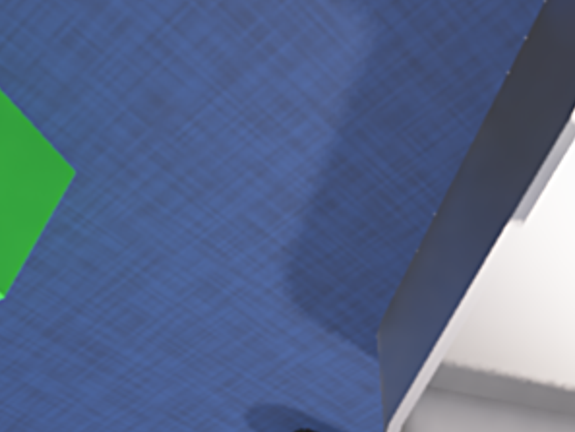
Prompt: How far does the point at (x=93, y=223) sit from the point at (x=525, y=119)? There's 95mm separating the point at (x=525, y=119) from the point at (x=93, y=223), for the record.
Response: 95mm.

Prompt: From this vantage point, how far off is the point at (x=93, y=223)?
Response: Approximately 150mm.

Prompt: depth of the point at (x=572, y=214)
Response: Approximately 137mm.

